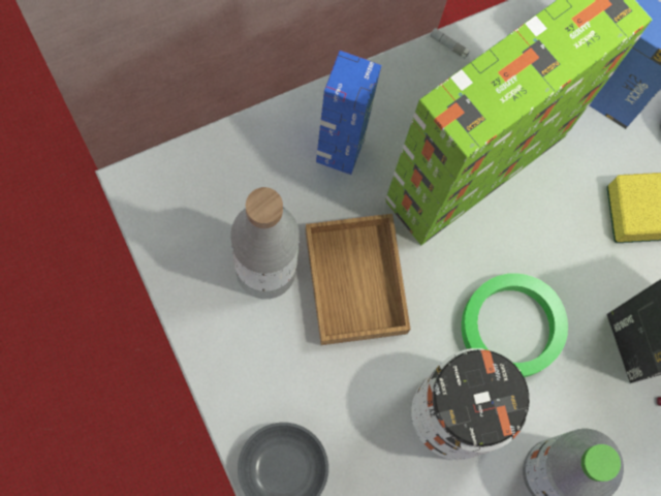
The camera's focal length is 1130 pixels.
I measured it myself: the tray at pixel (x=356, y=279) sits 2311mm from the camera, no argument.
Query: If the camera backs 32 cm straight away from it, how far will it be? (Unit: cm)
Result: 263.1 cm
